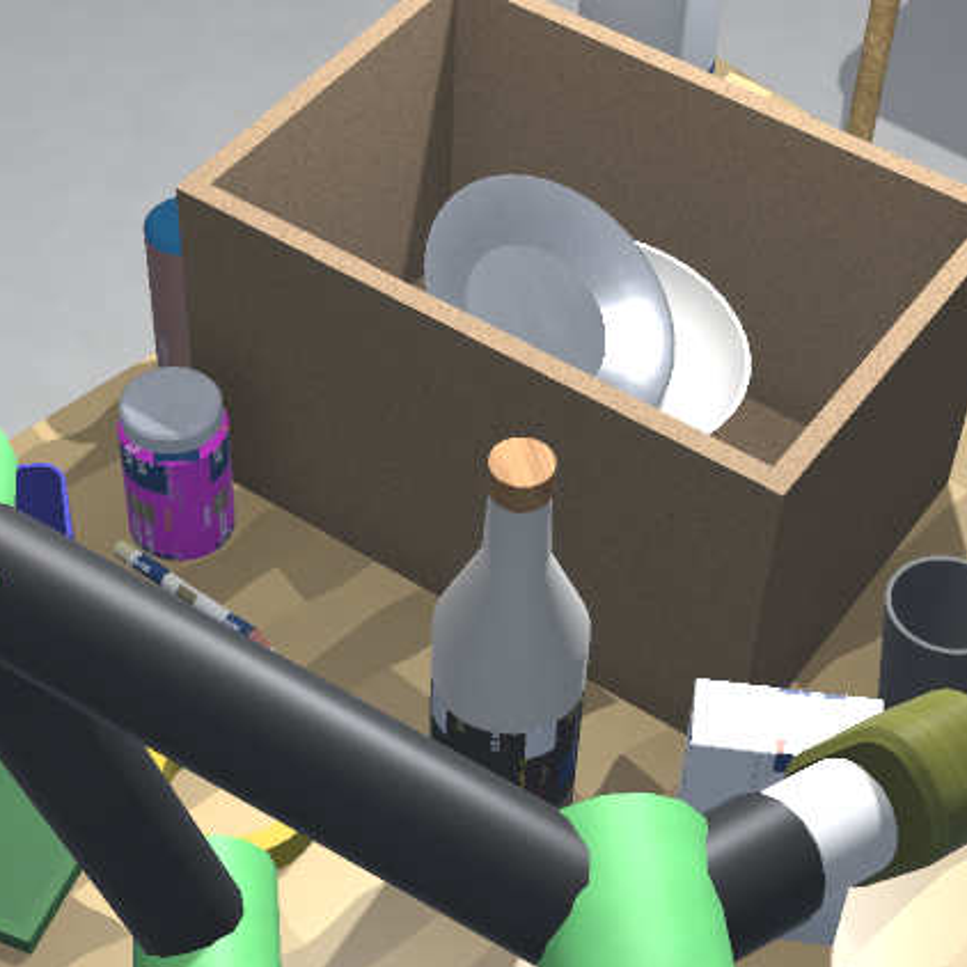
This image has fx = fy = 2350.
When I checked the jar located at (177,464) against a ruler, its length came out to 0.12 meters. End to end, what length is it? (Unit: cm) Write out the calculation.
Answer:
Actual span = 12.0 cm (from the question)
No estimate is needed, so the answer is 12.0 cm.
